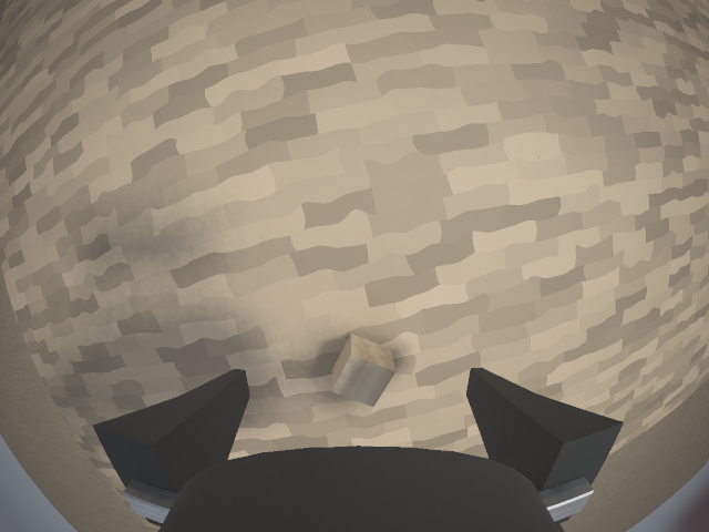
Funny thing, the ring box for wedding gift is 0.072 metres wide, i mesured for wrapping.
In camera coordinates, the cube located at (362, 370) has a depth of 0.118 metres.
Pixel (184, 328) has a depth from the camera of 0.136 metres.
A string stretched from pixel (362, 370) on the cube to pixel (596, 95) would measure 0.181 metres.
